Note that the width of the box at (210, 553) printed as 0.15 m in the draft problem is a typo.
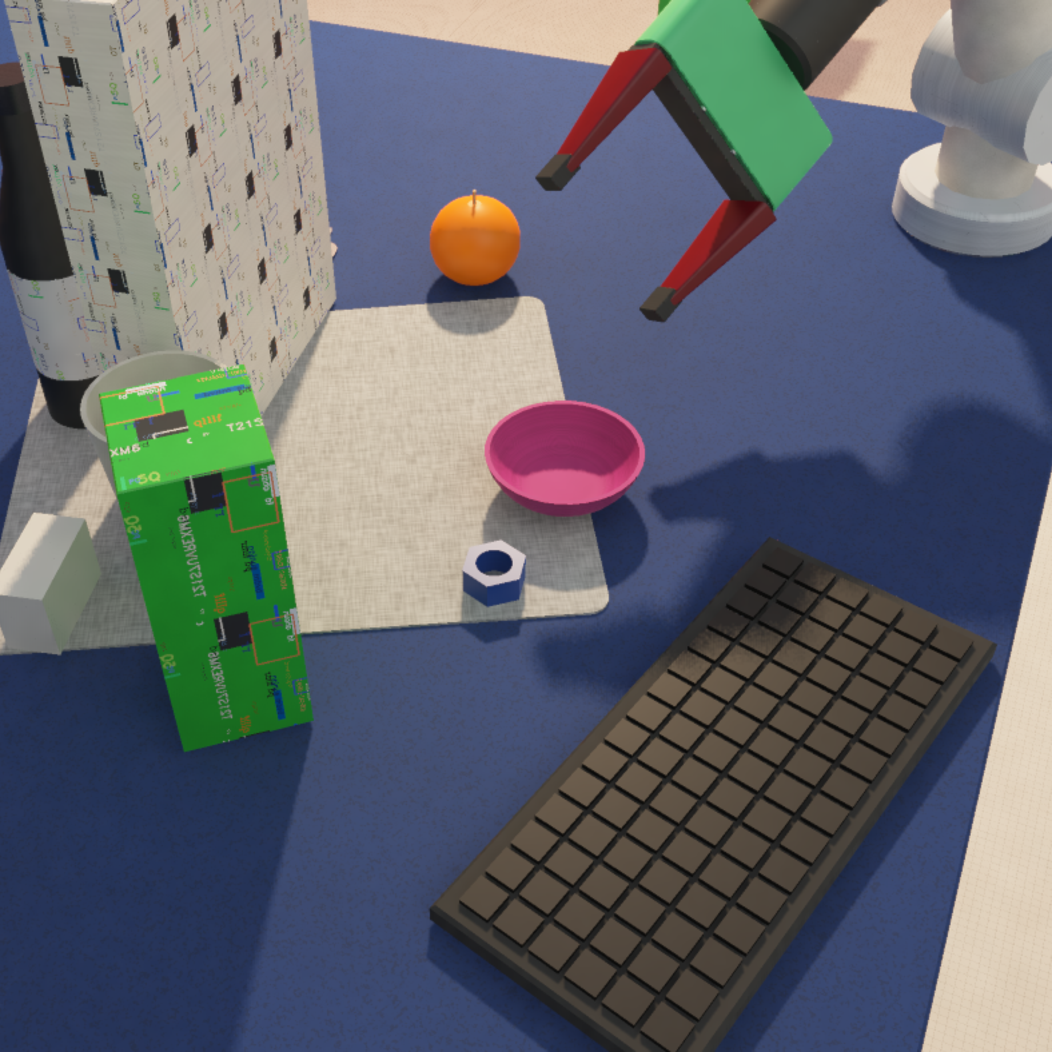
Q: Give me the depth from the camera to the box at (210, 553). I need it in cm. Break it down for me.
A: True size ≈ 6.8 cm
Edge pixels: (137, 573), (286, 542)
Size in pixels = √((286 - 137)² + (573 - 542)²) = 152 px
Focal length ≈ 1350 px
Depth = focal length · true size / size in pixels = 1350 · 6.8 / 152 = 60.4 cm
